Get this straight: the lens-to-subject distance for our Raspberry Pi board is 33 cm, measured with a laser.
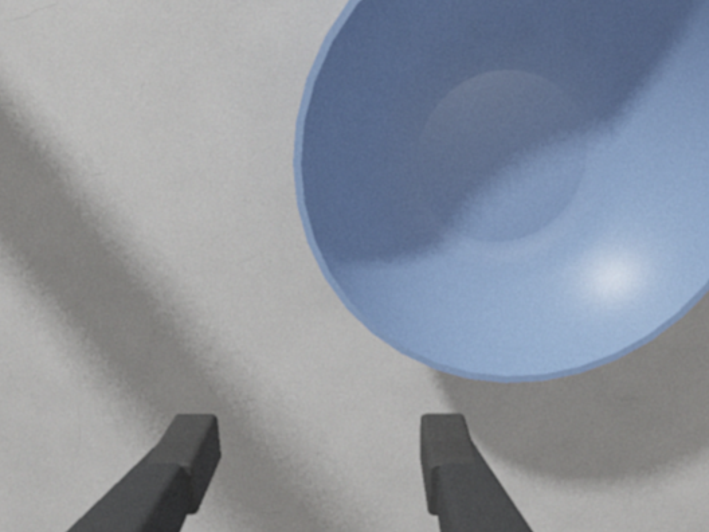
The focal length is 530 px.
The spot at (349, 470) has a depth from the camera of 28.4 cm.
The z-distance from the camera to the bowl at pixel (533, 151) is 23.2 cm.
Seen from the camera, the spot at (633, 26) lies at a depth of 20.3 cm.
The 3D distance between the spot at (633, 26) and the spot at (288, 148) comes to 14.6 cm.
